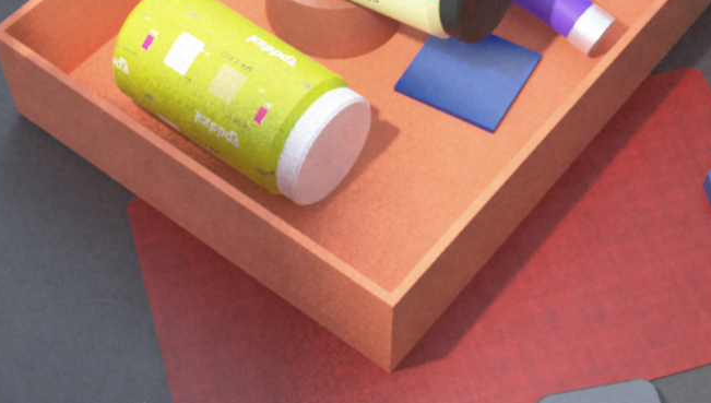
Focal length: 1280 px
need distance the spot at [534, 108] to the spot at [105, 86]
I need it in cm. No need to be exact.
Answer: I get 28 cm.
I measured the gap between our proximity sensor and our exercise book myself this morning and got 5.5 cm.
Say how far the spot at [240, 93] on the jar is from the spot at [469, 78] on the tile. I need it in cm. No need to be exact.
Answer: 17 cm or so.
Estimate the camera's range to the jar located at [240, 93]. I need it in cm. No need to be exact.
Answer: Around 73 cm.
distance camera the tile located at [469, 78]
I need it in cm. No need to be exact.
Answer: Roughly 83 cm from the viewpoint.
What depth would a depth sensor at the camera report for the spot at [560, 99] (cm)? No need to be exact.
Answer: Maybe 82 cm.
